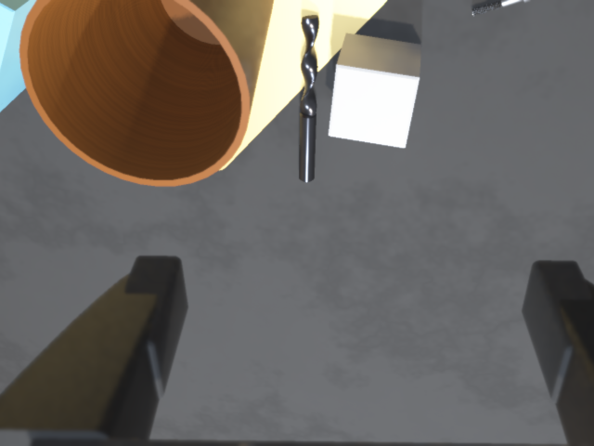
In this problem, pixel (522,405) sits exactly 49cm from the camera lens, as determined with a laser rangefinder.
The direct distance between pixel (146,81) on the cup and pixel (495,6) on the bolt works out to 16.7cm.
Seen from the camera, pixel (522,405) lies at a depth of 49cm.
